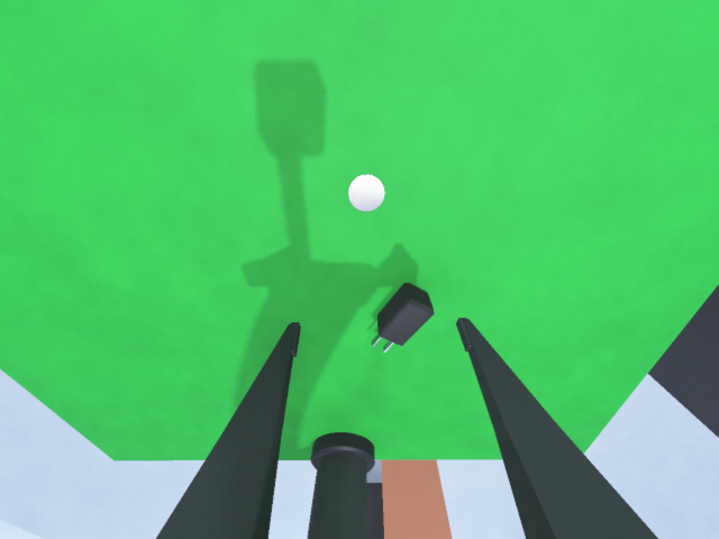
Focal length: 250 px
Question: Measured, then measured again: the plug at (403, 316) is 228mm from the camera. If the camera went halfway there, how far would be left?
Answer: That would be 114mm.

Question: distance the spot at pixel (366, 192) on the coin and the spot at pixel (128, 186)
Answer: I get 198mm.

